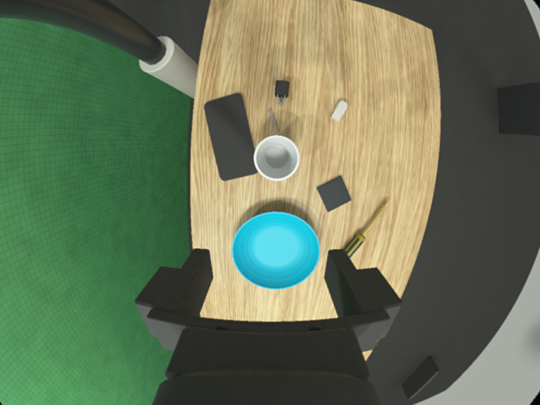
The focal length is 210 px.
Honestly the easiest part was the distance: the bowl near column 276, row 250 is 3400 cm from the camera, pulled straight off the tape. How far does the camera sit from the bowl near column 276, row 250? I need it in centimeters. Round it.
It looks closer to 42 cm, so I'd double-check that 3400 cm.

